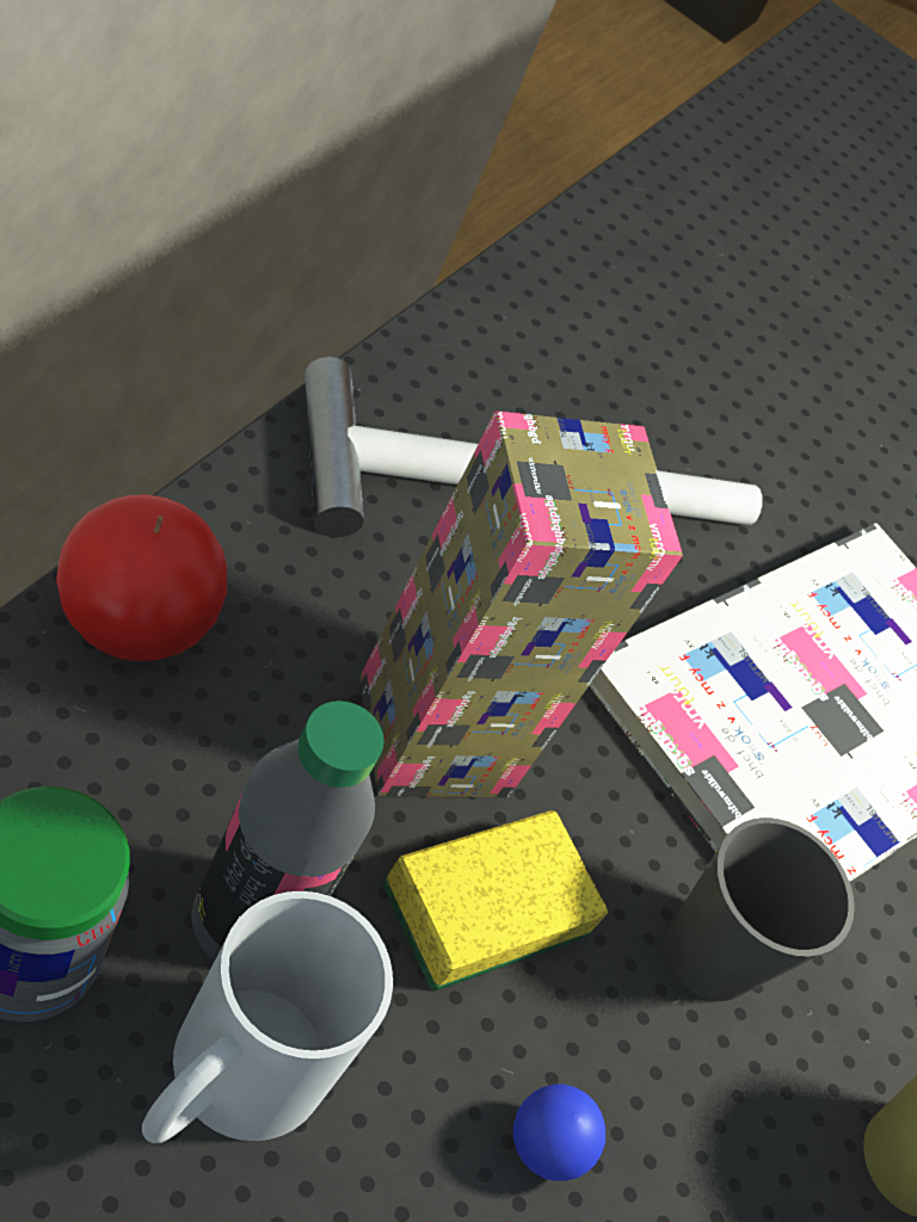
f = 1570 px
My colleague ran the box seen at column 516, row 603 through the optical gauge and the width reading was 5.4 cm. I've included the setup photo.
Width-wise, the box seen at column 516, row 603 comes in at 5.4 cm.
